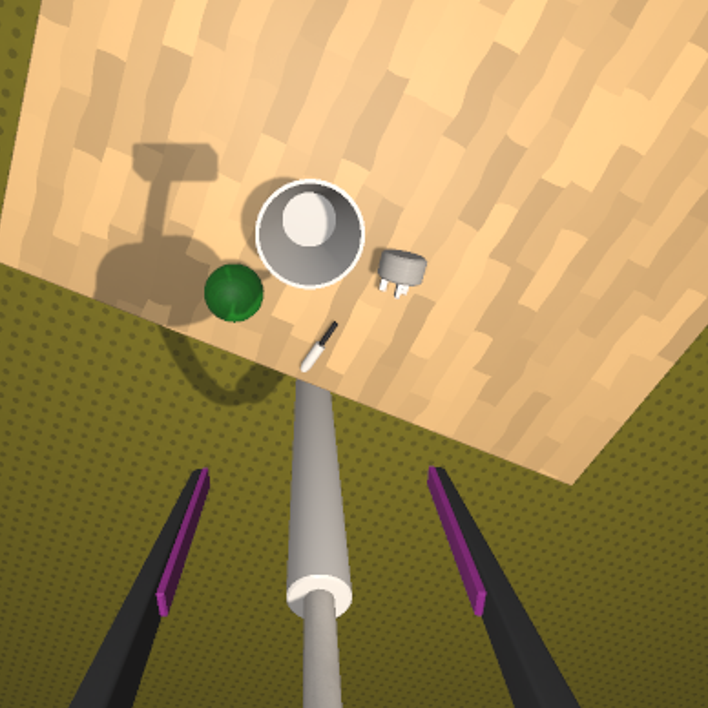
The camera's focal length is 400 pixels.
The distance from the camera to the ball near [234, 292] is 34 cm.
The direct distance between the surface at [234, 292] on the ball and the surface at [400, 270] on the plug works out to 15 cm.
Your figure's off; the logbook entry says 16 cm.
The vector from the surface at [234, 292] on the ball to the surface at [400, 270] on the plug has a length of 16 cm.
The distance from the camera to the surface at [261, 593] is 214 cm.
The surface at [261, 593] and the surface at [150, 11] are 239 cm apart.
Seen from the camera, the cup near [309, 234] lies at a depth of 40 cm.
